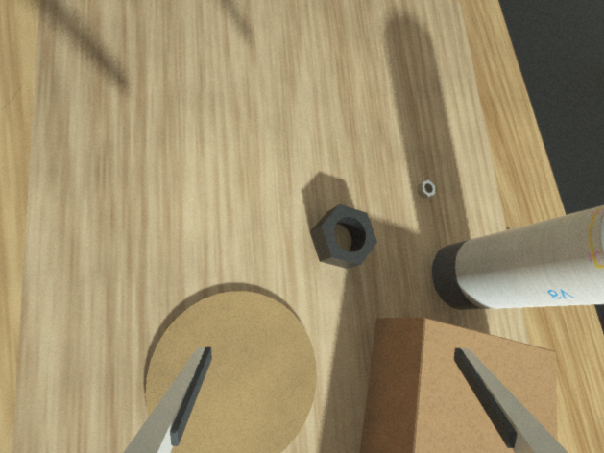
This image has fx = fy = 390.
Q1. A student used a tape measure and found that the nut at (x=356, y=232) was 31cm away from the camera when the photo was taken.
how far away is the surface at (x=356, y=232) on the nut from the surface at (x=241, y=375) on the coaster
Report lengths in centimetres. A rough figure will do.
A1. Straight line: 14cm.

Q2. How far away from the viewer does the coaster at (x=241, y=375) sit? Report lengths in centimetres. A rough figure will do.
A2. 26cm.

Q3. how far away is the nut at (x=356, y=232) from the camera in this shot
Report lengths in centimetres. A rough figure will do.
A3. It's 31cm away.

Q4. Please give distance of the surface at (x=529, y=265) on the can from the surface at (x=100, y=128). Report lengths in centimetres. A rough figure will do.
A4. 30cm

